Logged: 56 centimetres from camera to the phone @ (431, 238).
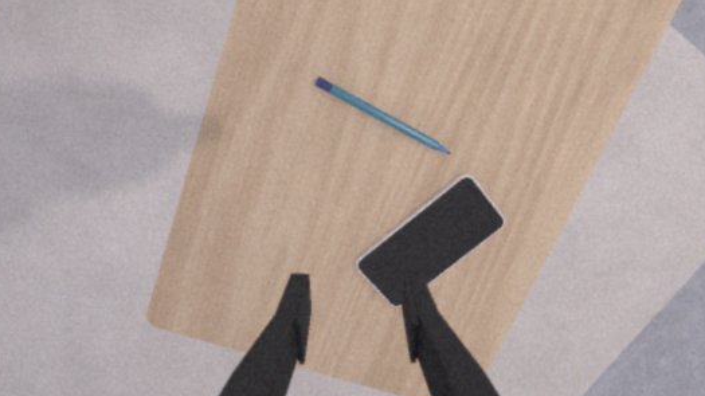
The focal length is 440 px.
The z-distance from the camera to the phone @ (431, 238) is 56 centimetres.
